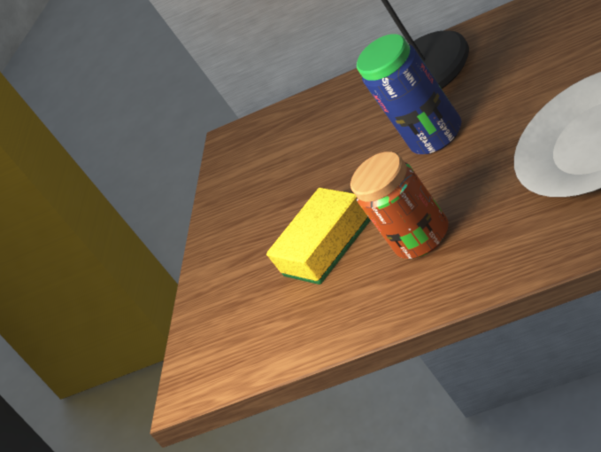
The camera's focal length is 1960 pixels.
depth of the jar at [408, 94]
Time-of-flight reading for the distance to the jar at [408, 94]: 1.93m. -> That's given as 1.93m.
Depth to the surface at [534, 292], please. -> The depth is 1.74m.
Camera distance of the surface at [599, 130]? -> 1.85m.
